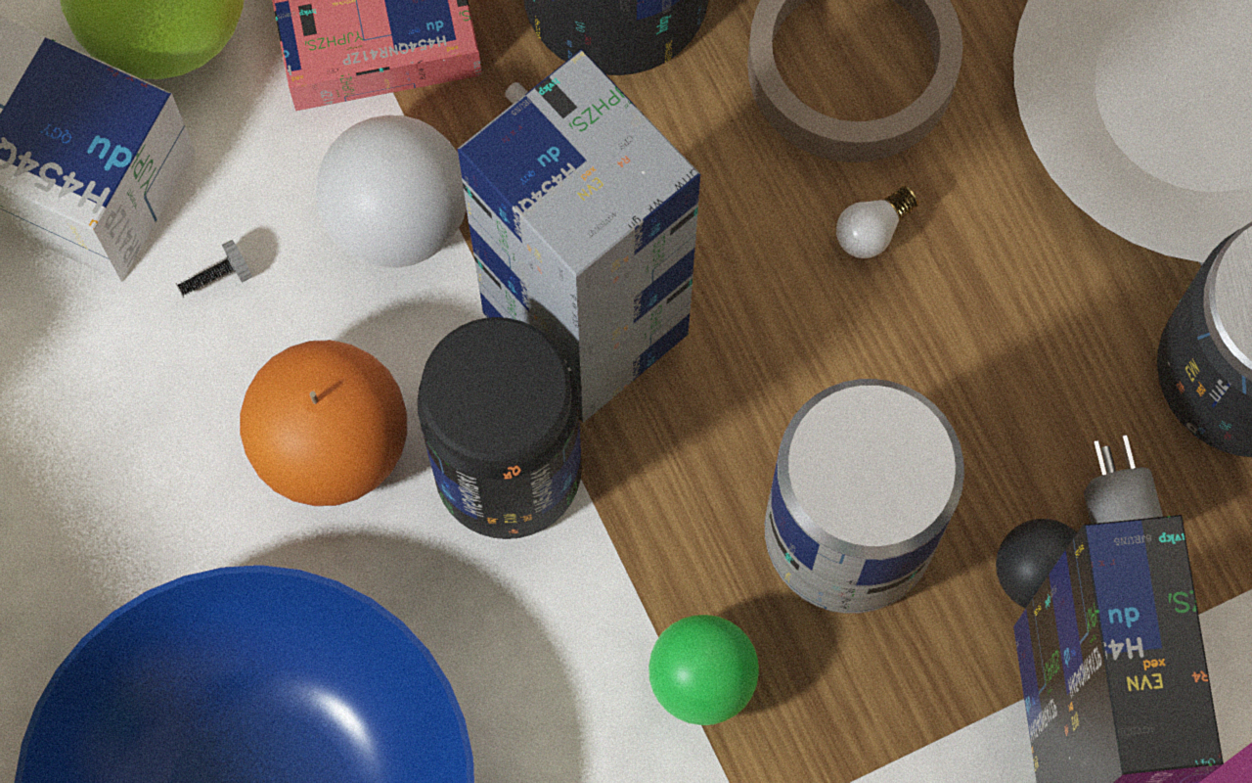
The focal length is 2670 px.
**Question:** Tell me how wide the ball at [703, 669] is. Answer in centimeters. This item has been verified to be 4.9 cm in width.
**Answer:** You said it's 4.9 cm.

